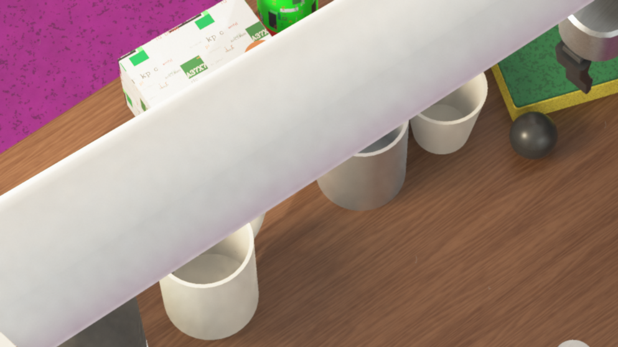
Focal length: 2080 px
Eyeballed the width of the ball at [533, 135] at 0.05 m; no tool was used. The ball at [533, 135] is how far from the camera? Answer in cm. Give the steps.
Real span ~ 4.2 cm
Opposite edges: (509, 135), (557, 135)
Span in pixels = 557 - 509 = 48 px
Depth = focal length * real span / span in pixels = 2080 * 4.2 / 48 = 182.0 cm
